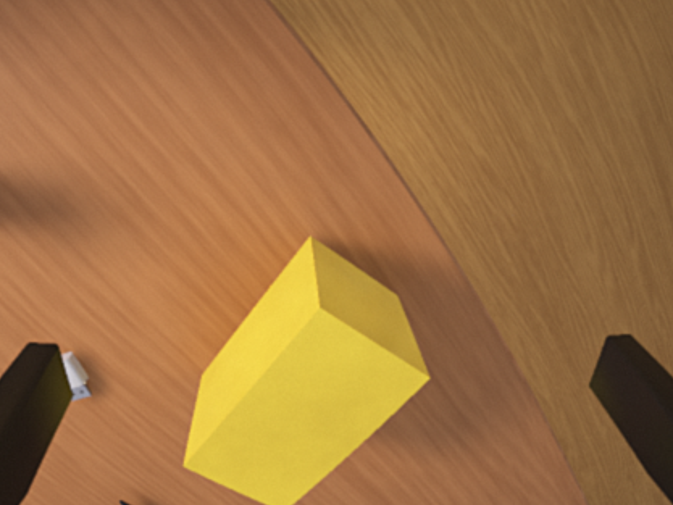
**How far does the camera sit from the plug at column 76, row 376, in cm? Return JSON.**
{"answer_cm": 24.2}

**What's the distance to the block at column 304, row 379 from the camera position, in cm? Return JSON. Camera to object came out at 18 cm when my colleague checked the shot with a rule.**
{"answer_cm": 18}

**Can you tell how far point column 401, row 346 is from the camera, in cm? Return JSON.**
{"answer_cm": 19.1}

